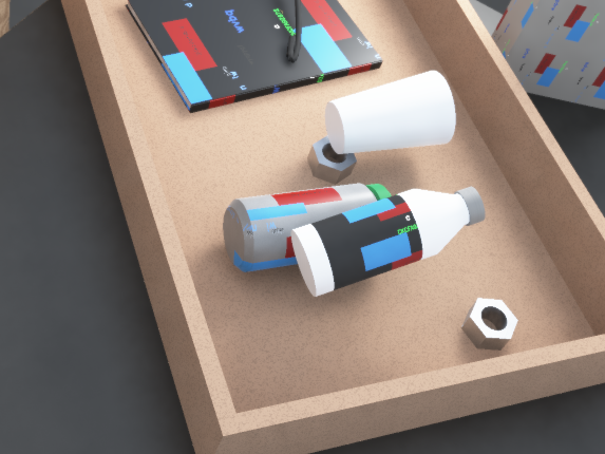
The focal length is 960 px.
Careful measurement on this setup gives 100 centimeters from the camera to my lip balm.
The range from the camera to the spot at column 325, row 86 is 98 centimeters.
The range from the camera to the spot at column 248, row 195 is 86.8 centimeters.
